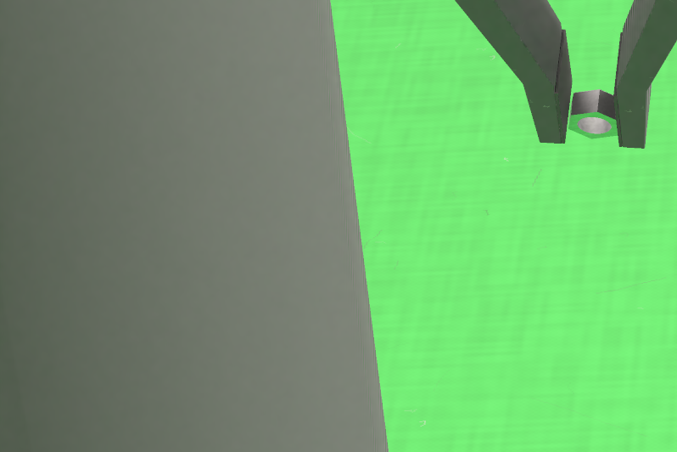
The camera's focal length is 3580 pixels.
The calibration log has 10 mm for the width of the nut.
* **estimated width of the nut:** 10 mm.
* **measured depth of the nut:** 793 mm.
